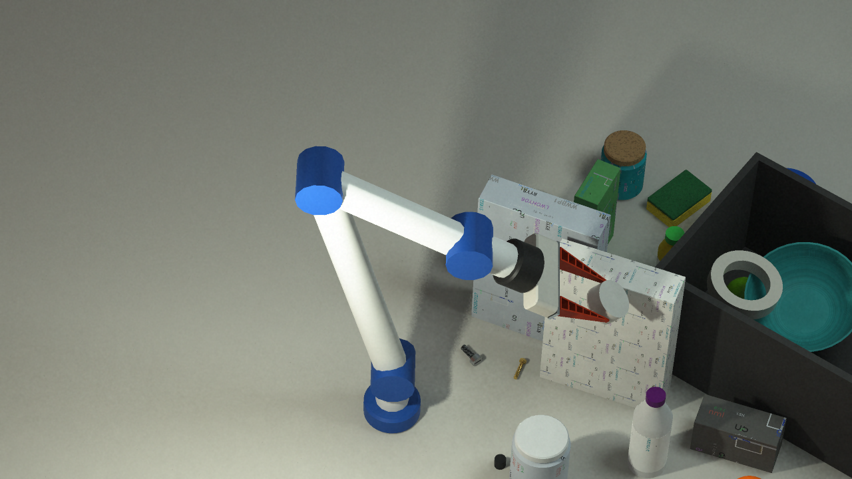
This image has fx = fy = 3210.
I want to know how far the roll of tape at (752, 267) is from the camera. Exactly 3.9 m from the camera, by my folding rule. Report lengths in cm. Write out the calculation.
Depth = 390.0 cm, as given
No estimate is needed, so the answer is 390.0 cm.
